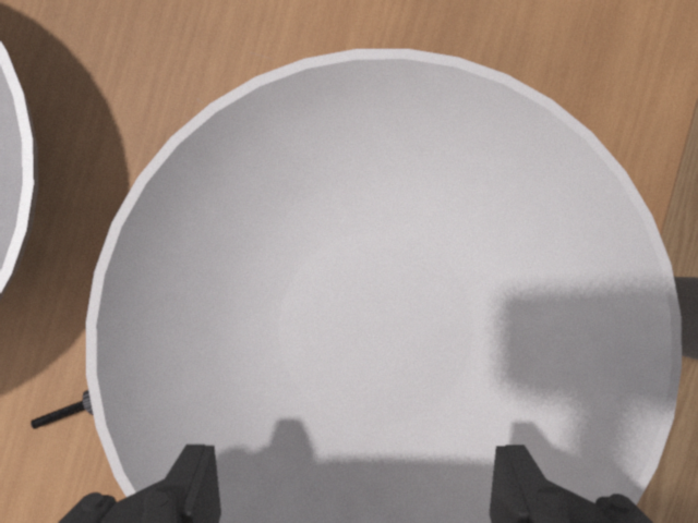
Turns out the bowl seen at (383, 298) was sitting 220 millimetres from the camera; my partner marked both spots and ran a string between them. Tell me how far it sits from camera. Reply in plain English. The depth at the bowl seen at (383, 298) is 220 millimetres.
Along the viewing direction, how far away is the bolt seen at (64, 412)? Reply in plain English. The bolt seen at (64, 412) is at a depth of 216 millimetres.
